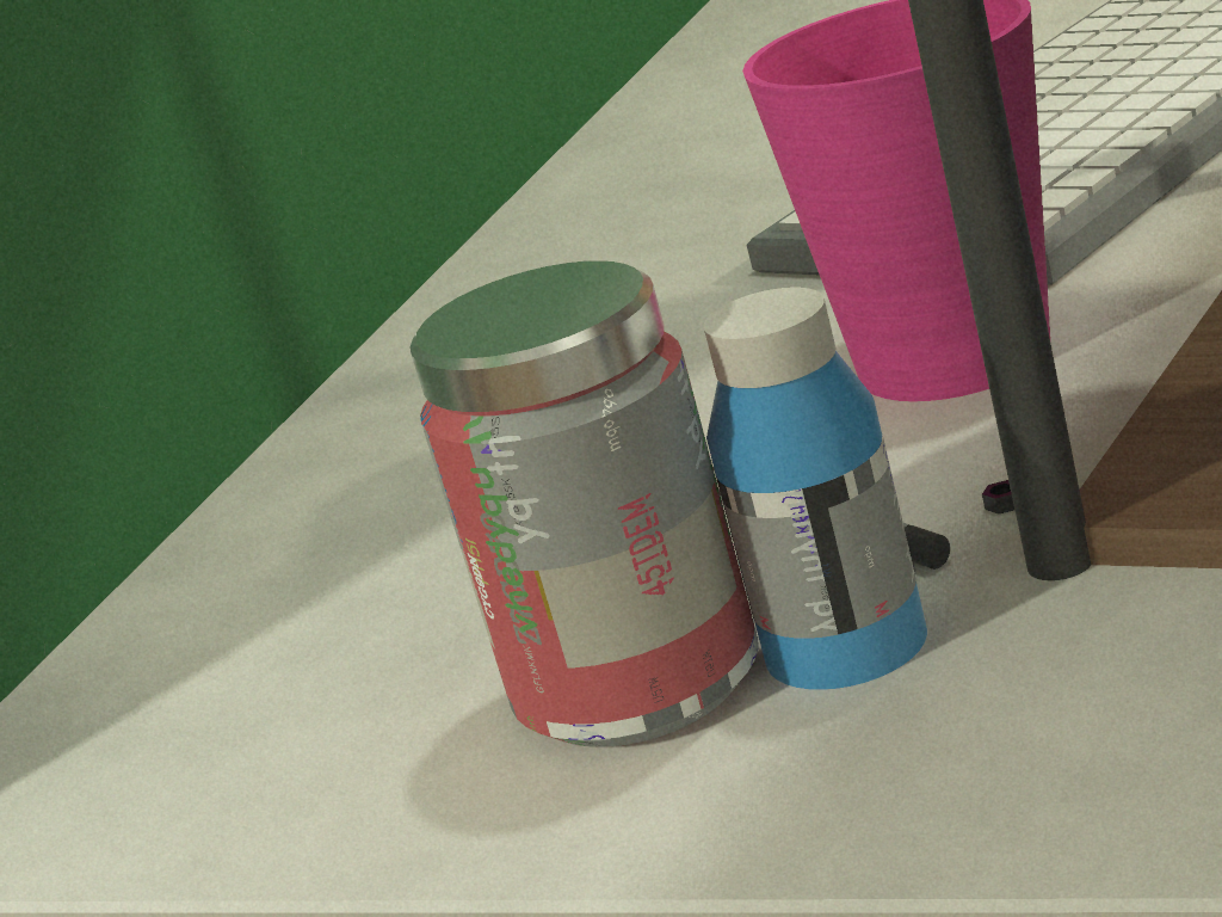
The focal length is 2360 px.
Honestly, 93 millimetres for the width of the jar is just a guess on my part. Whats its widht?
65 millimetres
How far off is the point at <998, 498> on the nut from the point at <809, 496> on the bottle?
101 millimetres
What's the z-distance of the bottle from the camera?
567 millimetres
